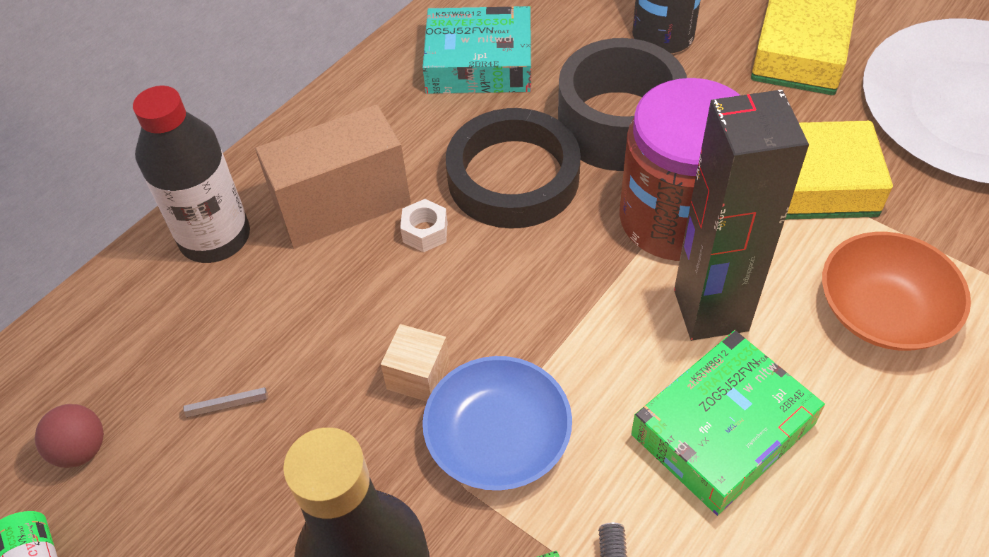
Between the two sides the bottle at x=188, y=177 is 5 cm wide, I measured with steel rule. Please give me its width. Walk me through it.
Actual size ~ 5.0 cm (your figure)
No estimate is needed, so the answer is 5.0 cm.
